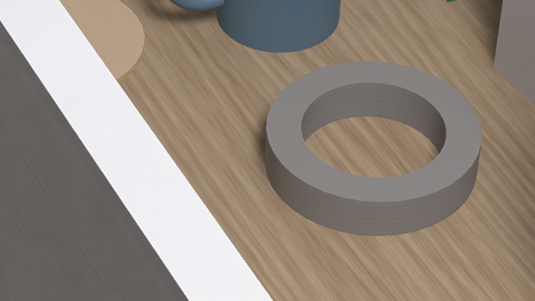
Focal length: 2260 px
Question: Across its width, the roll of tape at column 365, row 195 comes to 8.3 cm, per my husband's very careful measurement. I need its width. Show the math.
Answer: Actual size = 8.3 cm, as given
Answer: 8.3 cm
